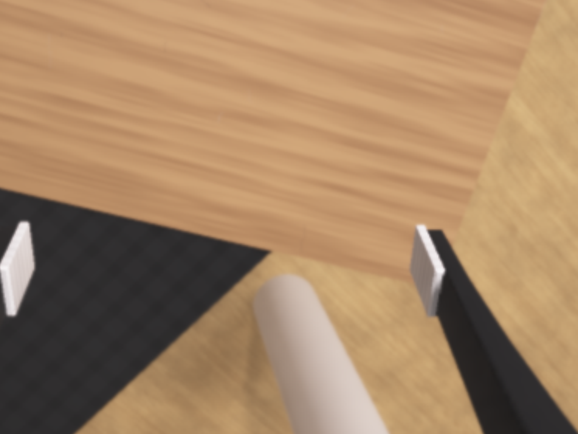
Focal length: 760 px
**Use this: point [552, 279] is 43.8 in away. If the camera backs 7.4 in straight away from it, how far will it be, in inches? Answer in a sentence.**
Going by the figure you gave, it's 51.2 in.

